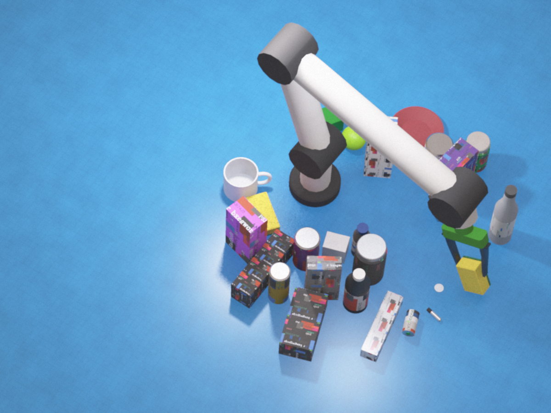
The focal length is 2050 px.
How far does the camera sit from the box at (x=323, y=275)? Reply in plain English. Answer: Estimated at 16.7 feet.
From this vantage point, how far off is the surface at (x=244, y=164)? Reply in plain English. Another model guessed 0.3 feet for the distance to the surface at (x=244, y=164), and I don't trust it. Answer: Roughly 17.5 feet.
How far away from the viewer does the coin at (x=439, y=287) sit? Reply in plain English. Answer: 17.2 feet from the camera.
